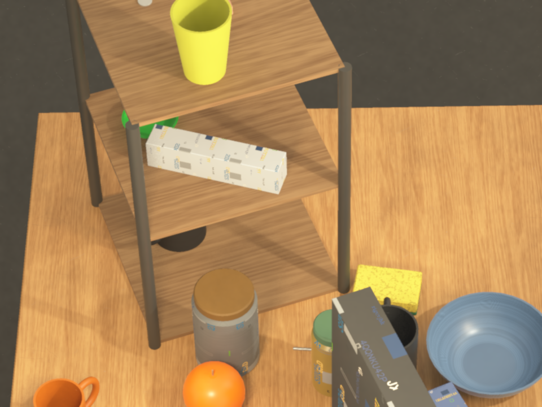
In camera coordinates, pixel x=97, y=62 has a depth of 4.26 meters.
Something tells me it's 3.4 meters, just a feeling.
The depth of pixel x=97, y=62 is 4.26 meters.
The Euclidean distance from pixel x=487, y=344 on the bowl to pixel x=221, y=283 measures 0.39 meters.
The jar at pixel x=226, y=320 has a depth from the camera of 2.86 meters.
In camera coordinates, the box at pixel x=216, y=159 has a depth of 2.86 meters.
